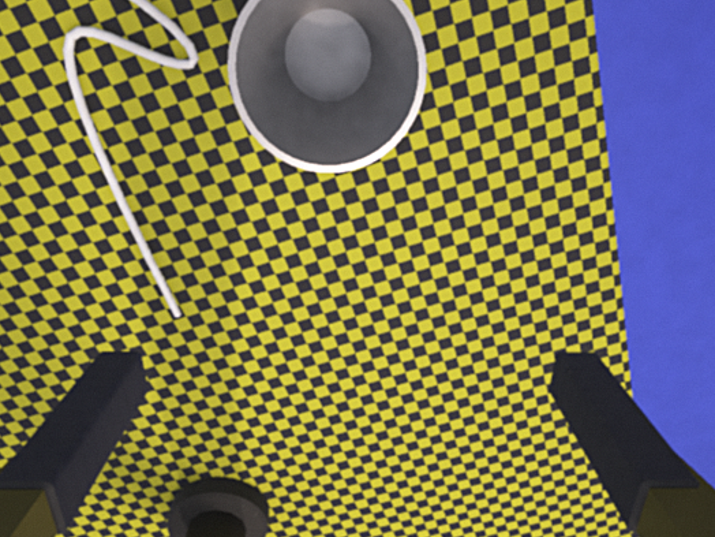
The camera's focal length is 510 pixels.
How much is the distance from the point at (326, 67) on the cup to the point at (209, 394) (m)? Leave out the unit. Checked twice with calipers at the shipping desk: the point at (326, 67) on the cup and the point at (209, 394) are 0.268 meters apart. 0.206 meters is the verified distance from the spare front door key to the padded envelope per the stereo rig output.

0.268

